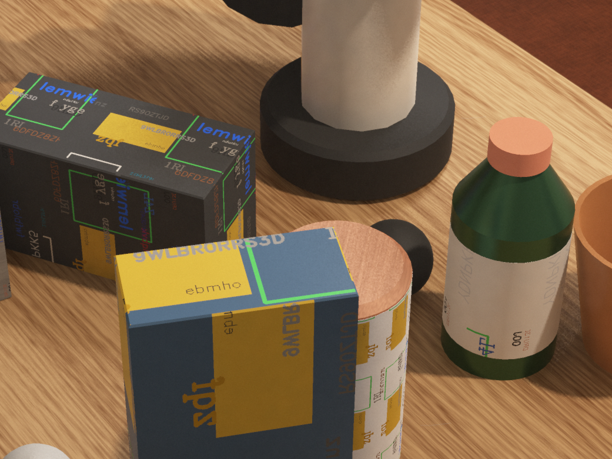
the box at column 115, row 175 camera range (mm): 872
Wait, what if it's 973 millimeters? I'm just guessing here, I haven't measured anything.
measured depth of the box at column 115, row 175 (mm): 872
